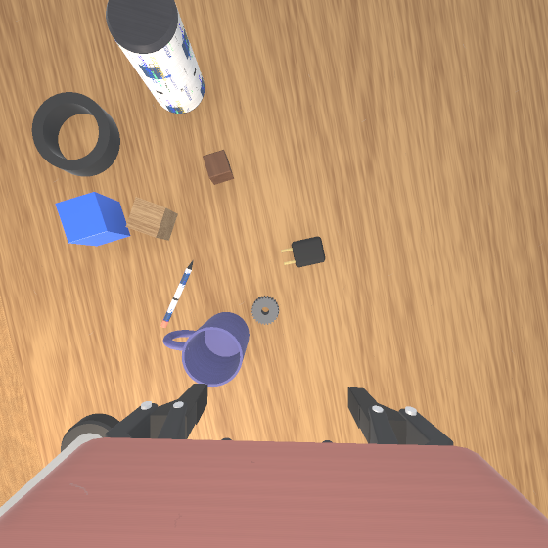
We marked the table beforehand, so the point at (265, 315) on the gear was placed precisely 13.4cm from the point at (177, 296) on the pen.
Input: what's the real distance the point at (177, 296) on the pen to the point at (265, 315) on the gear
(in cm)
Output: 13.4cm
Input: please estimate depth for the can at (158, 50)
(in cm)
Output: 25.3cm
